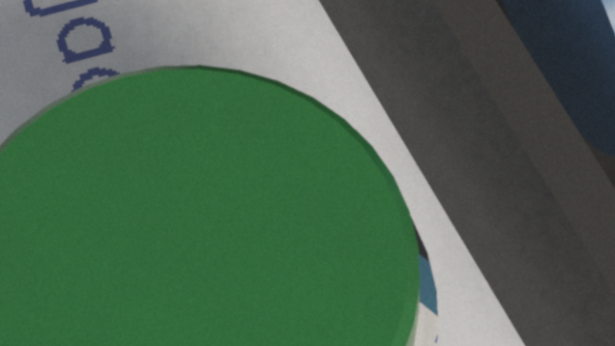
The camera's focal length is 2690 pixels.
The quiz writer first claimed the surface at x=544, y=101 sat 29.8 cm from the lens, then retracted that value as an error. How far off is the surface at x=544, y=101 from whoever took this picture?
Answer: 50.3 cm
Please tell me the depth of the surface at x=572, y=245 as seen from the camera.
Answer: 49.6 cm
